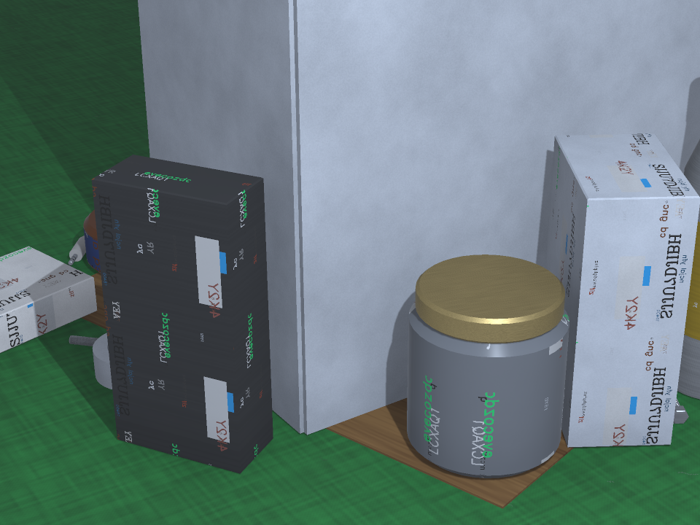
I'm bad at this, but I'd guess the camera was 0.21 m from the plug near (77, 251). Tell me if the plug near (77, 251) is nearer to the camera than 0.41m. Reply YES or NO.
NO

